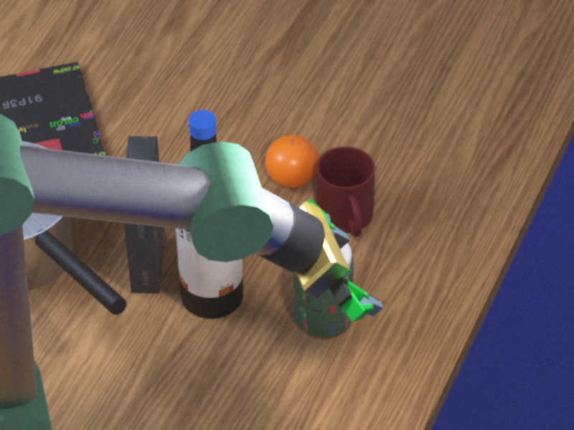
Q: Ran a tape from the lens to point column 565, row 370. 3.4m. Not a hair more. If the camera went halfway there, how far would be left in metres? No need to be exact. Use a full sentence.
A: That comes to 1.7m.
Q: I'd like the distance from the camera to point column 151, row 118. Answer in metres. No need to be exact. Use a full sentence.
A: The depth of point column 151, row 118 is 2.6m.
